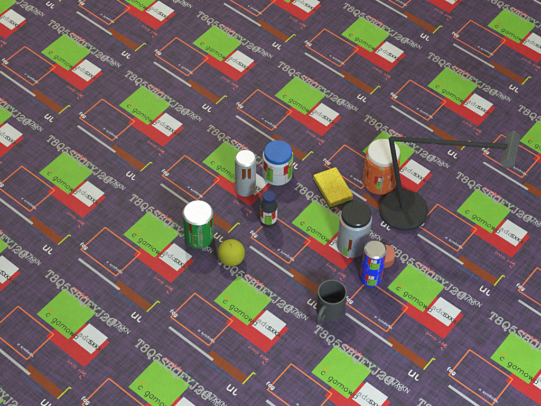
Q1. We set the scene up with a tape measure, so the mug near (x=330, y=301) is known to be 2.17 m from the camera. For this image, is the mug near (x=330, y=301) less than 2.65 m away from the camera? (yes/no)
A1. Yes.

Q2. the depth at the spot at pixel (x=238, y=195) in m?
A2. 2.31 m.

